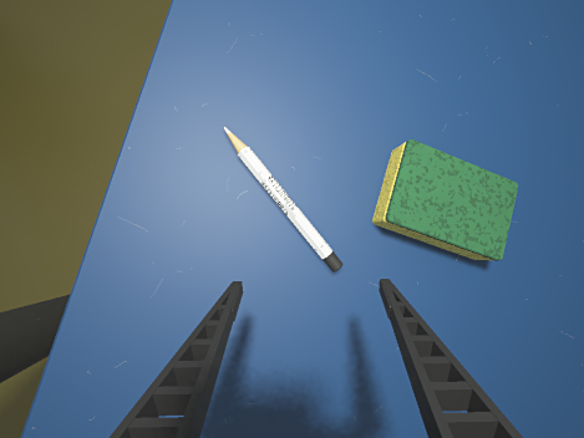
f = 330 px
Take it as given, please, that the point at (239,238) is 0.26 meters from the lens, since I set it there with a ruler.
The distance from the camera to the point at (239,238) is 0.26 meters.
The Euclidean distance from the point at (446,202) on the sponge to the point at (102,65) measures 1.24 meters.
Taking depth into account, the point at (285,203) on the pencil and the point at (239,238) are 0.04 meters apart.
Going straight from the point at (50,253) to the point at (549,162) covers 1.24 meters.
